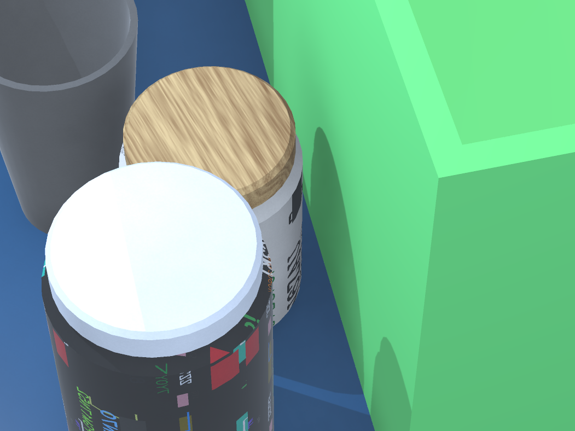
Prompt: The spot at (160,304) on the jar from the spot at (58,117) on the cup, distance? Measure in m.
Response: 0.14 metres

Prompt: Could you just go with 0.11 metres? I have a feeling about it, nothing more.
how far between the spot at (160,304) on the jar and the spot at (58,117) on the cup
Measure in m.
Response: 0.14 metres

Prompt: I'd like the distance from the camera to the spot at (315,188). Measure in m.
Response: 0.77 metres

